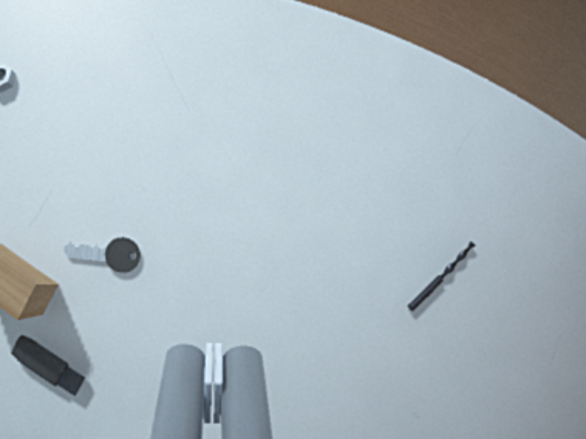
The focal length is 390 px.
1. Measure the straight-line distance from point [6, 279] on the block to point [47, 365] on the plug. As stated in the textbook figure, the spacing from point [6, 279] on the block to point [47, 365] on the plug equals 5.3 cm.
5.3 cm.
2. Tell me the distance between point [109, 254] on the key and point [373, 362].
Approximately 15.9 cm.
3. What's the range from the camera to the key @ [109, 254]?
Approximately 18.5 cm.
